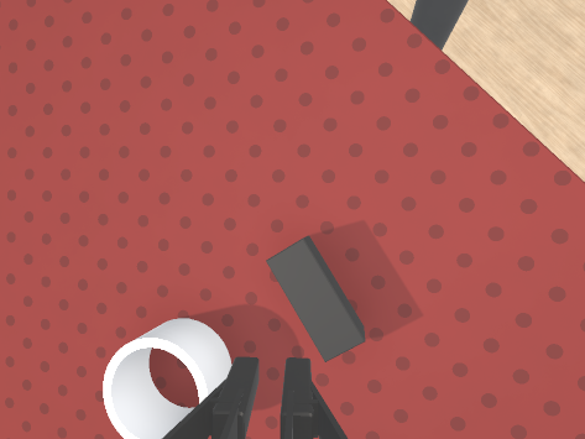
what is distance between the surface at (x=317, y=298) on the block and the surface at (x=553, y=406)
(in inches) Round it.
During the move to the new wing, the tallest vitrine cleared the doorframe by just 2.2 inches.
Roughly 8 inches in a straight line.
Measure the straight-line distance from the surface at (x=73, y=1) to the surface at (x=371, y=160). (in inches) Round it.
I get 13 inches.
